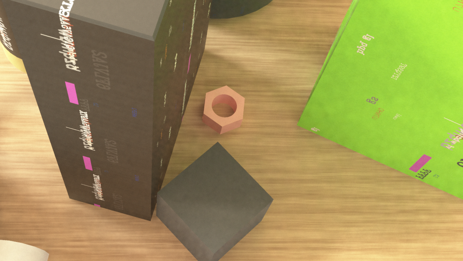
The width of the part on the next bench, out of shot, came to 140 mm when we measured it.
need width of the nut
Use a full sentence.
The width of the nut is 19 mm.
